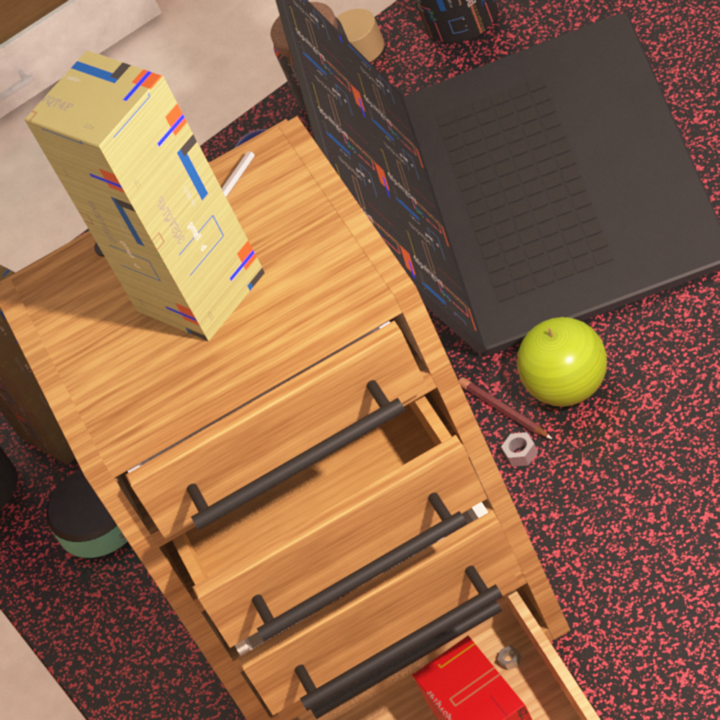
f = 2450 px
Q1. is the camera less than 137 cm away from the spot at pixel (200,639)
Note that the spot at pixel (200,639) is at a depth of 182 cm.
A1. No

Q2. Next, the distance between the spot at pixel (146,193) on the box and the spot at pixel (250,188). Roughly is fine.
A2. 19 cm

